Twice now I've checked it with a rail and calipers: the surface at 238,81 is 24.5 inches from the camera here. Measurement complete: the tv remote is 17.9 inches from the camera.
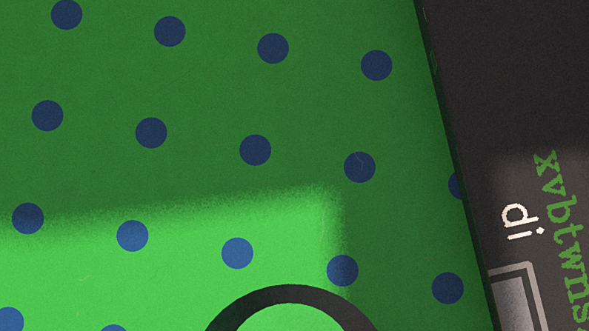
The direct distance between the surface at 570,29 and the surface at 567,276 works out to 2.5 inches.
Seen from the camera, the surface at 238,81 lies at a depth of 24.5 inches.
